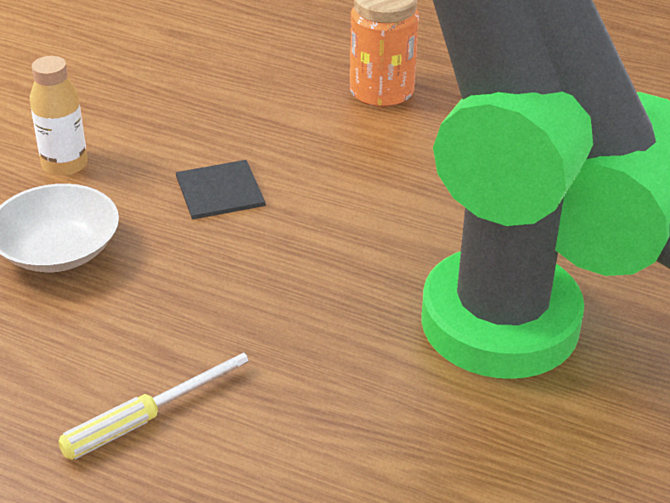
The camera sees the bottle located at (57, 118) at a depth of 110 centimetres.
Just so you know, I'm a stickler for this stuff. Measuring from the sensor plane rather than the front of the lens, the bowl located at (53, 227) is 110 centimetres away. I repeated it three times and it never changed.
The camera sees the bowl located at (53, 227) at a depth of 110 centimetres.
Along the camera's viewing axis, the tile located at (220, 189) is 114.3 centimetres out.
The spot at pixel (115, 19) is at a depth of 139.6 centimetres.
